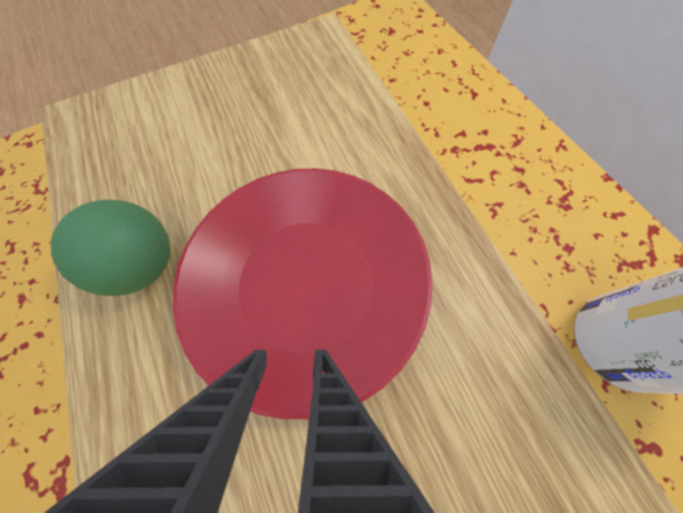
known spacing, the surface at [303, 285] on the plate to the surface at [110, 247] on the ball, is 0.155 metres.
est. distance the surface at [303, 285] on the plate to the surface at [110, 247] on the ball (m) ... 0.155
